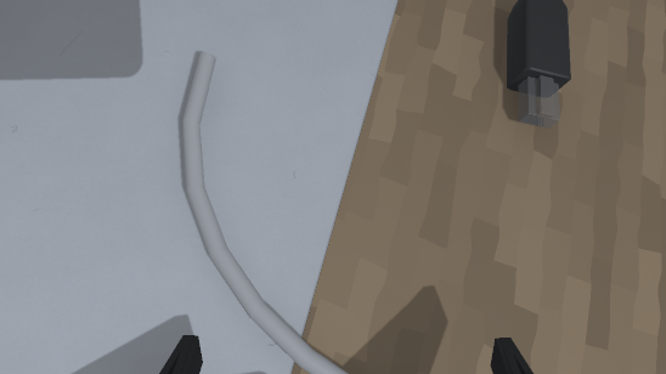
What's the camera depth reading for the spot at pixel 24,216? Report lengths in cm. Approx. 14.6 cm
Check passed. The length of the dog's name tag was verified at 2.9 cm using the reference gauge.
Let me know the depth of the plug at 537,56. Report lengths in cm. Approx. 18.3 cm
